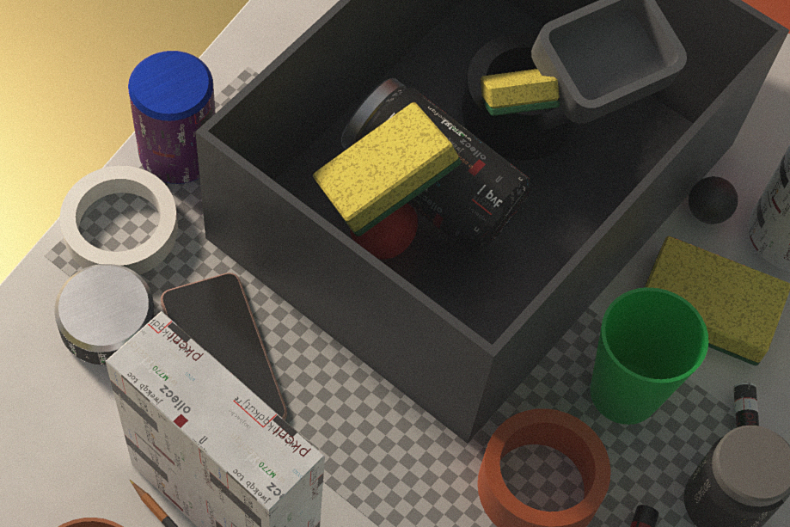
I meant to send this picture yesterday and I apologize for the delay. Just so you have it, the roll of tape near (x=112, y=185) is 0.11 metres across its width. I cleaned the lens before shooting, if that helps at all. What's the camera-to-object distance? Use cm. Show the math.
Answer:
Actual size ~ 11.0 cm (from the question)
Edge pixels: (60, 212), (177, 225)
Size in pixels = sqrt((177 - 60)**2 + (225 - 212)**2) = 118 px
Focal length ~ 1440 px
Depth = focal length * actual size / size in pixels = 1440 * 11.0 / 118 = 134.2 cm
